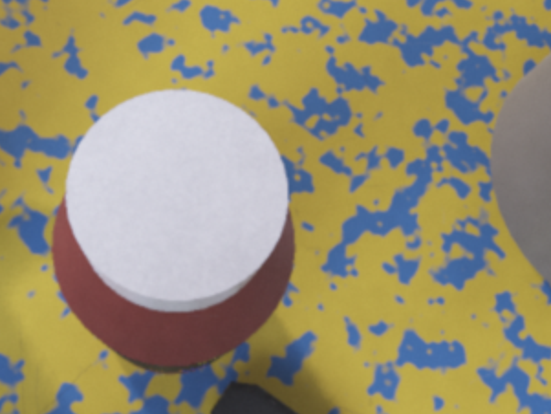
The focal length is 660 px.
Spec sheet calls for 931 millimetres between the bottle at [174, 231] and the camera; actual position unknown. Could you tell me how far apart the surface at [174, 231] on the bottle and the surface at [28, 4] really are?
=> It comes to 146 millimetres.
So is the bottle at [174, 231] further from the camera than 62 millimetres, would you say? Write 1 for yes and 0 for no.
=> 1
